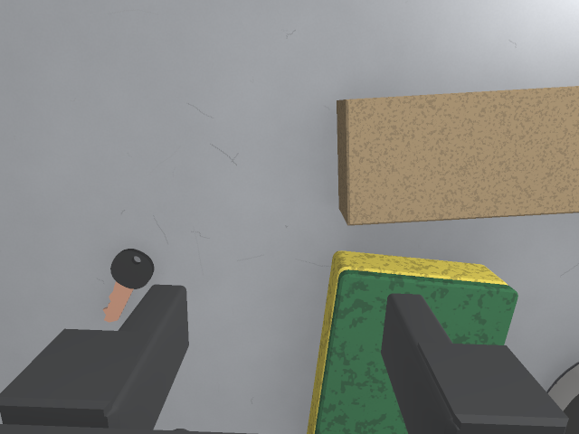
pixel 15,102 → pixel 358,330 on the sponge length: 169 millimetres
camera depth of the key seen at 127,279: 180 millimetres
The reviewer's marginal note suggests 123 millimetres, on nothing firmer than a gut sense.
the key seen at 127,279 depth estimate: 180 millimetres
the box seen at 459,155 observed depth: 141 millimetres
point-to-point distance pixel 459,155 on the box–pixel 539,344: 119 millimetres
